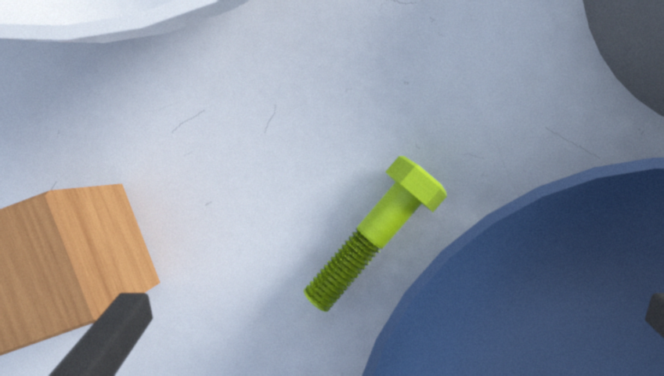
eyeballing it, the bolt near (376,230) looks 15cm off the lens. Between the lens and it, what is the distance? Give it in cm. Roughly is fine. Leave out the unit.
14
